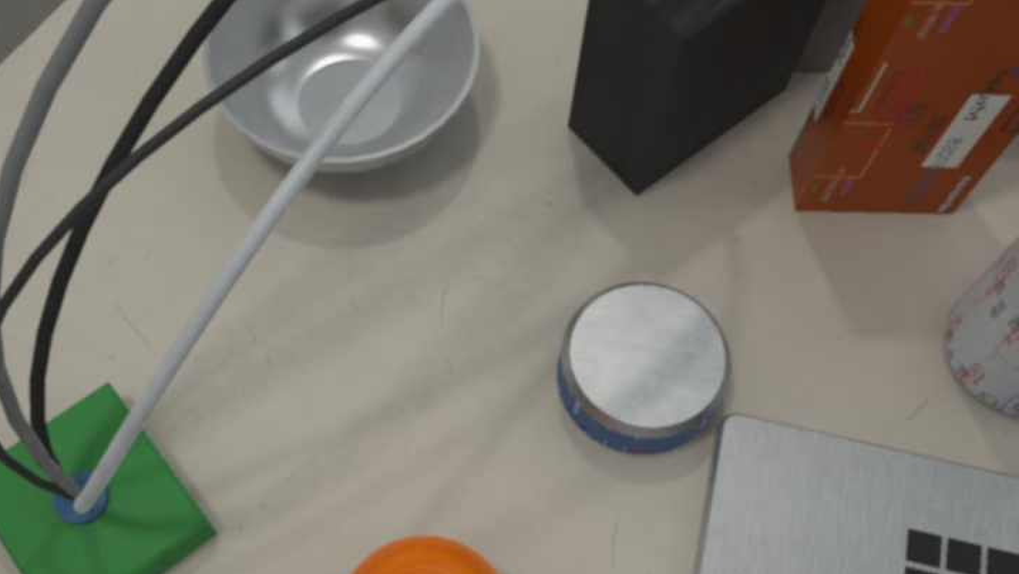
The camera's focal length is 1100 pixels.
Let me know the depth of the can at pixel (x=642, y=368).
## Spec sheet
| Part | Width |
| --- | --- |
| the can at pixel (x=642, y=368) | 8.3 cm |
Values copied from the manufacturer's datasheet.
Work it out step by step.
True size = 8.3 cm, as given
Edges: (566, 330), (718, 406)
Apparent size = √((718 − 566)² + (406 − 330)²) = 170 px
Distance = focal length × true size ÷ apparent size = 1100 × 8.3 ÷ 170 = 53.7 cm
